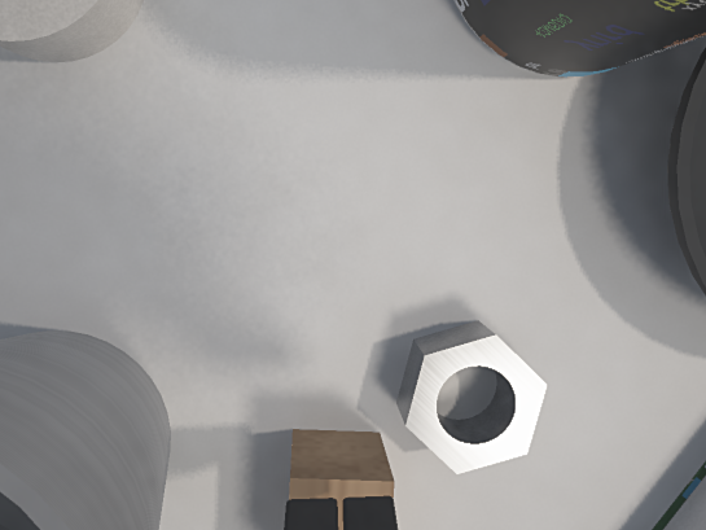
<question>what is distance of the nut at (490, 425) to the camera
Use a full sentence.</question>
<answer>The camera sees the nut at (490, 425) at a depth of 173 millimeters.</answer>
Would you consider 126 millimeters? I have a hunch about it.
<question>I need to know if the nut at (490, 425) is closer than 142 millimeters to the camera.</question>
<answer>No</answer>
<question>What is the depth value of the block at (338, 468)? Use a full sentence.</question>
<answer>The depth of the block at (338, 468) is 156 millimeters.</answer>
